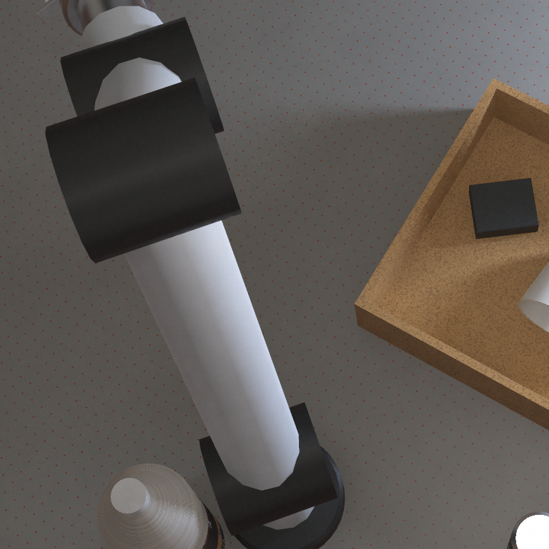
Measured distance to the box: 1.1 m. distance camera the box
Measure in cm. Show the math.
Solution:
Depth = 110.0 cm (your figure)
No estimate is needed, so the answer is 110.0 cm.
